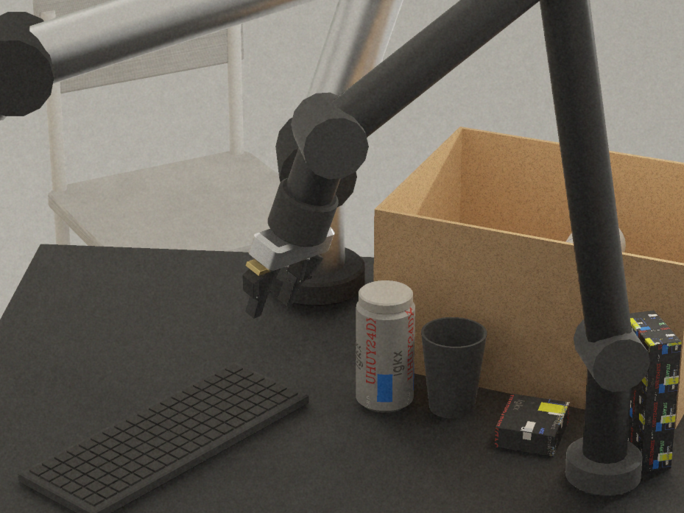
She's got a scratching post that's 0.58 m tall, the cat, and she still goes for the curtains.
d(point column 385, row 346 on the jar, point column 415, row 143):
2.87 m
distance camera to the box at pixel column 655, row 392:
2.28 m
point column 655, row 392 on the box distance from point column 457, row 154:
0.56 m
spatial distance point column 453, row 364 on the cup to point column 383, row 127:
2.99 m
